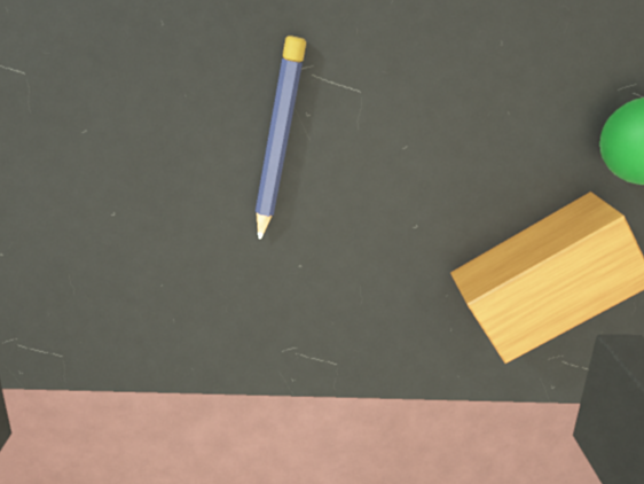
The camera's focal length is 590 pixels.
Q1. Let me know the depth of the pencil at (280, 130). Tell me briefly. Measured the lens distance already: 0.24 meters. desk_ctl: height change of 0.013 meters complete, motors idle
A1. The stated value is 0.24 meters.

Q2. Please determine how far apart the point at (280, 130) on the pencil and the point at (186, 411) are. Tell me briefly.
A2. 1.071 meters

